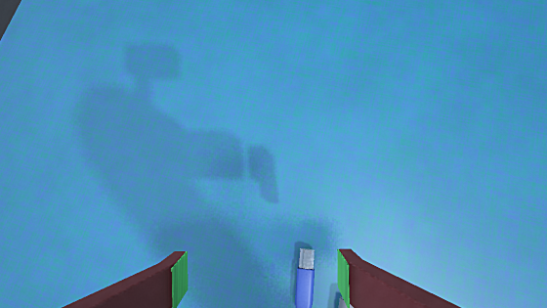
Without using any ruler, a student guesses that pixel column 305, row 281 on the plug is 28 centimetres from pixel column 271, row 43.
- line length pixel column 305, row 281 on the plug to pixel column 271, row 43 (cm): 23
